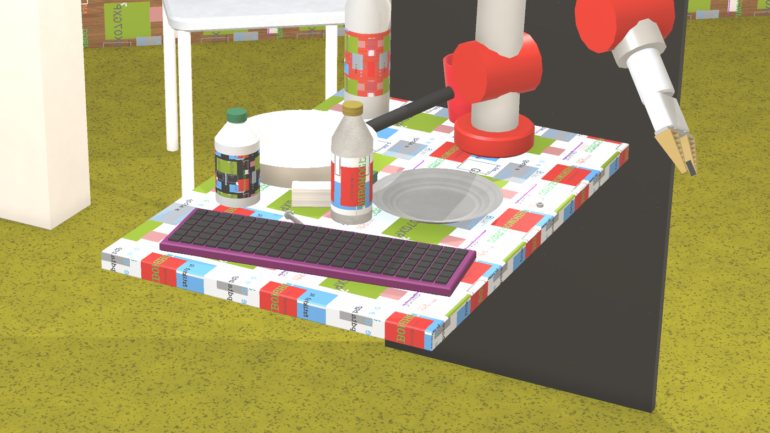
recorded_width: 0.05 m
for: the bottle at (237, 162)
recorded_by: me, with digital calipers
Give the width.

The span of the bottle at (237, 162) from edge to edge is 0.05 m.

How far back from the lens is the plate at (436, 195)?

The plate at (436, 195) has a depth from the camera of 2.34 m.

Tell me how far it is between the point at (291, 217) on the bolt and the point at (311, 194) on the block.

Between the point at (291, 217) on the bolt and the point at (311, 194) on the block, the distance is 0.05 m.

